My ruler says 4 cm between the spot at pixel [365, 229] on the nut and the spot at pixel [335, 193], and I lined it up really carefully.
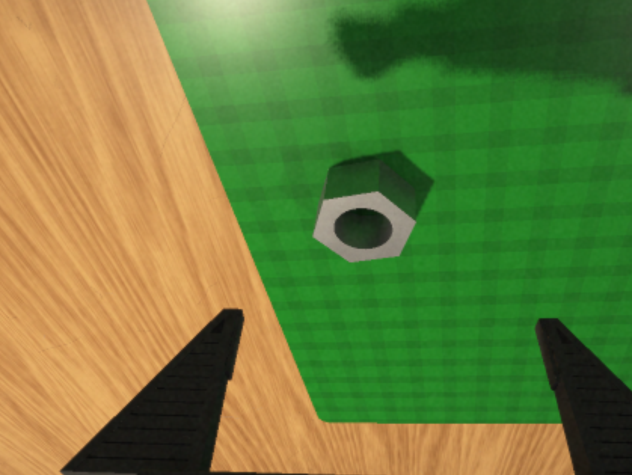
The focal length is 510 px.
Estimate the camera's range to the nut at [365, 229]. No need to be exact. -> 28 cm
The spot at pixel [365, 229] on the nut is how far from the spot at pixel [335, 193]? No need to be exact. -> 4 cm
